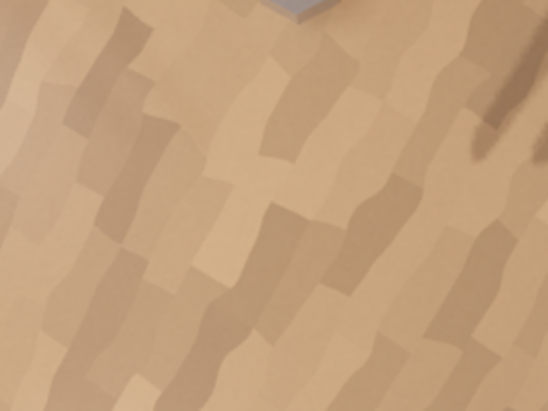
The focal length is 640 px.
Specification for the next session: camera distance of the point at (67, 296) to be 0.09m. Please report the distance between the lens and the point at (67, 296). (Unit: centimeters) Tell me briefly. I'd estimate 16.4 centimeters.
